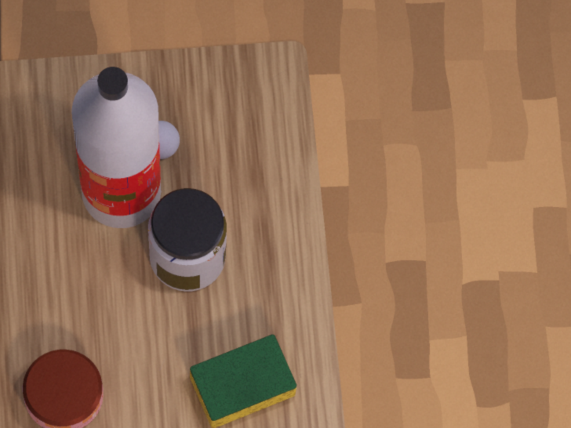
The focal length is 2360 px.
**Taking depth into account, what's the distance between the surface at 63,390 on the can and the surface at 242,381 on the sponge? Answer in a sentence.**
Taking depth into account, the surface at 63,390 on the can and the surface at 242,381 on the sponge are 19 cm apart.

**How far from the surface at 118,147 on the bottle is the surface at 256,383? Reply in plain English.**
Straight-line distance, the surface at 118,147 on the bottle to the surface at 256,383: 31 cm.

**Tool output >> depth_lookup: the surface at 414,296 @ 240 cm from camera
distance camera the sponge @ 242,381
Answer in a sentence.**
The range from the camera to the sponge @ 242,381 is 233 cm.

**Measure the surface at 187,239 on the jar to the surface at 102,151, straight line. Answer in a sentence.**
The Euclidean distance from the surface at 187,239 on the jar to the surface at 102,151 measures 14 cm.

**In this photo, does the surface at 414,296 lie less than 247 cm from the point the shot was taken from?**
yep

